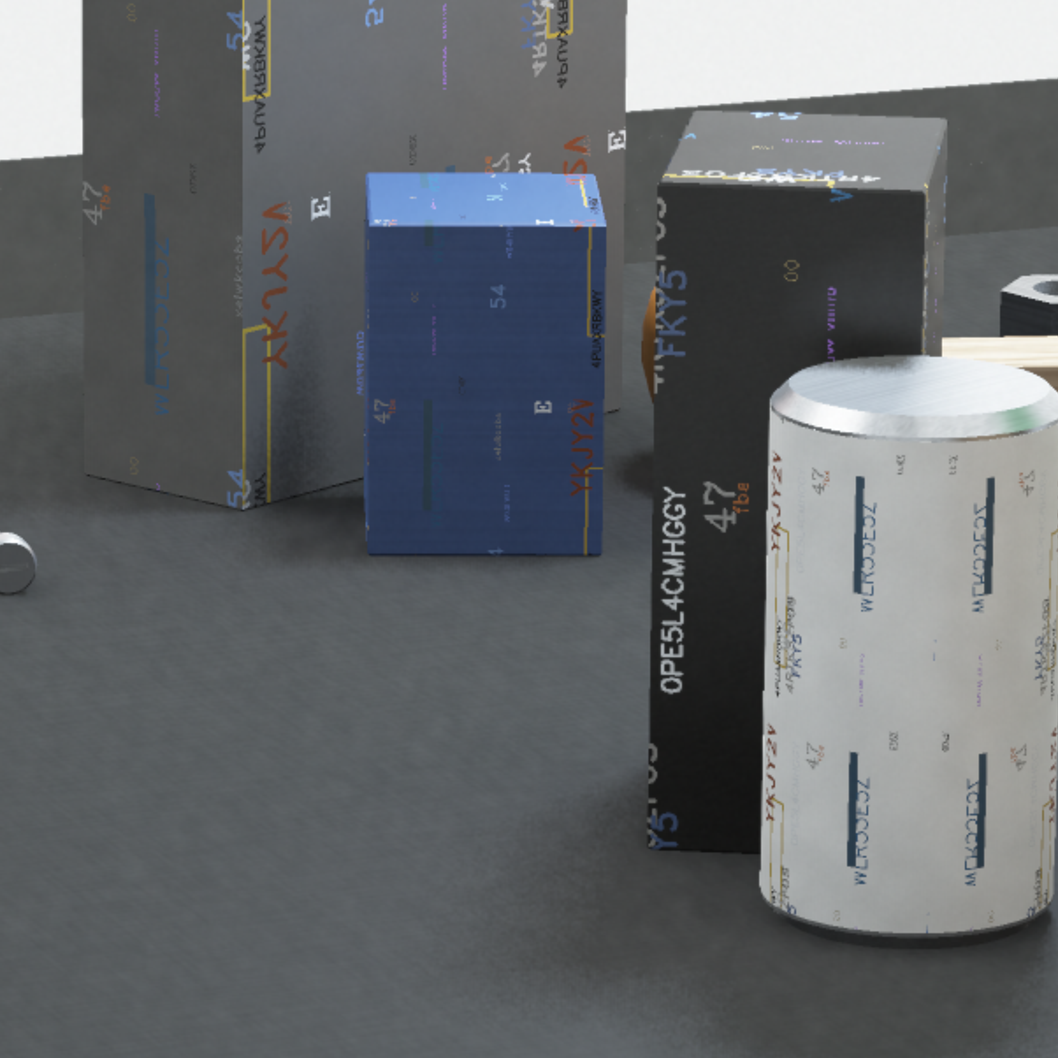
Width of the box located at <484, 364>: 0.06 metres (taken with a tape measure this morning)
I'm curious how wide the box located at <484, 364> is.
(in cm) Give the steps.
Real size ≈ 6.0 cm, as given
So the width is 6.0 cm.
